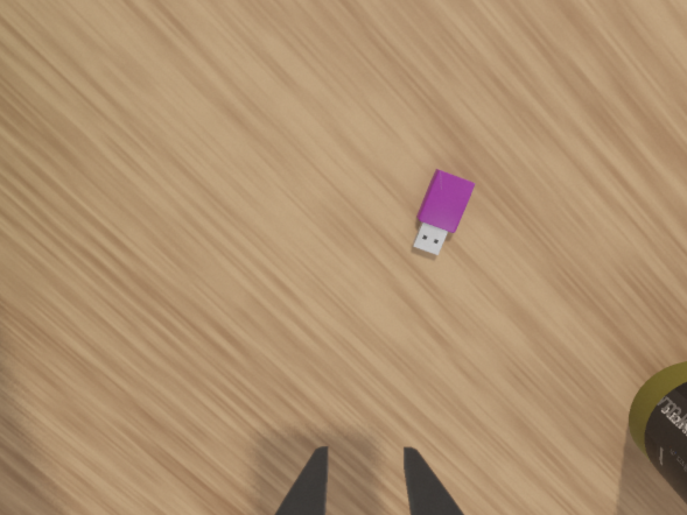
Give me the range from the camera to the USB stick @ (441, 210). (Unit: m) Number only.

0.23

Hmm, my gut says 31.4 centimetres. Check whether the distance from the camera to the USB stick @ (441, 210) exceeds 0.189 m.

yep

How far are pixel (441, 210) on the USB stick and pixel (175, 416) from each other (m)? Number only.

0.165

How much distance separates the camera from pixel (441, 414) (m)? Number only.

0.265

